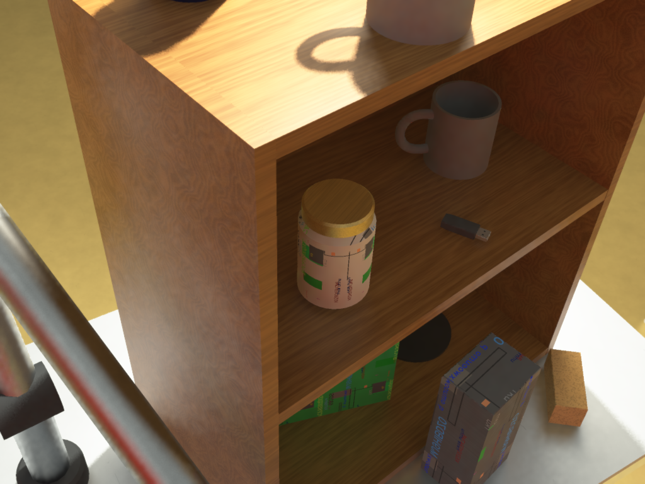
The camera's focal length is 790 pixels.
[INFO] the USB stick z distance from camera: 0.76 m.
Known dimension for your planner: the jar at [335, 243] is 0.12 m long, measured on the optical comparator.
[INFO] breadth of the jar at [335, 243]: 0.07 m.
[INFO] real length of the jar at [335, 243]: 0.12 m.
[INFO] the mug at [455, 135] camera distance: 0.84 m.
